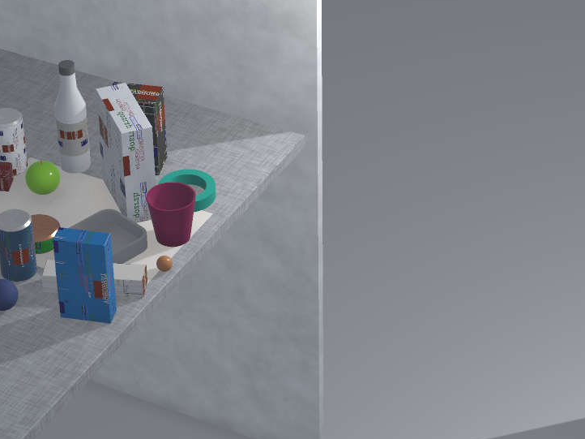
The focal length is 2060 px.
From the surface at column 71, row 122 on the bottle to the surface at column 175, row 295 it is 2.5 feet.
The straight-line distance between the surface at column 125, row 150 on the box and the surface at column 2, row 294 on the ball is 1.2 feet.
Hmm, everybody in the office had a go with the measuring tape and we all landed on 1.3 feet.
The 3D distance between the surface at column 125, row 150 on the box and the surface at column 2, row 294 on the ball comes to 1.3 feet.
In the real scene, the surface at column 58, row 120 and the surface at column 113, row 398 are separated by 3.9 feet, point to point.
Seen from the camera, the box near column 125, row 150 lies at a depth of 13.6 feet.
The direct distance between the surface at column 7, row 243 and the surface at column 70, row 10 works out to 2.8 feet.
